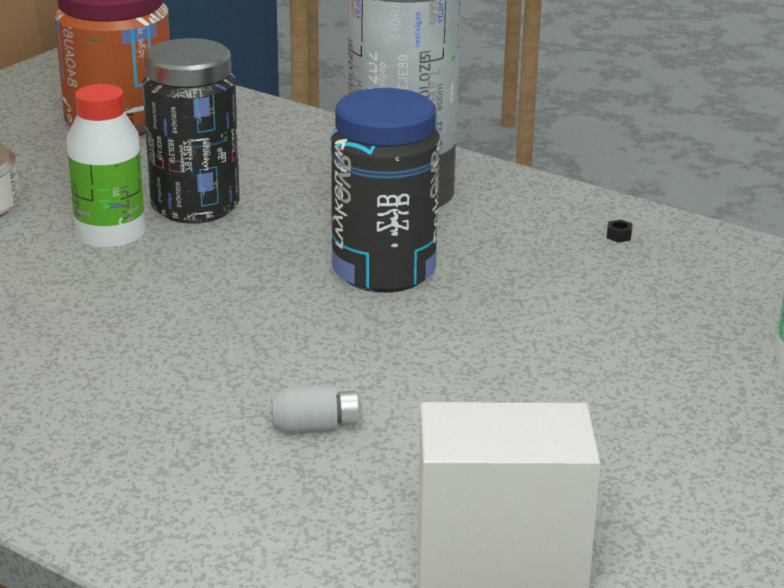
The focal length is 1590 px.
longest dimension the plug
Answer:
I make the plug about 48 millimetres.
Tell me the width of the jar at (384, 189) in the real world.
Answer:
I'd put it at 64 millimetres.
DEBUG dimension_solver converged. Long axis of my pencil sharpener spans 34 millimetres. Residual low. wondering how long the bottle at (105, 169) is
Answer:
around 105 millimetres
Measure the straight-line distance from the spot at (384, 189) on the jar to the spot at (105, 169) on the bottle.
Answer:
About 190 millimetres apart.
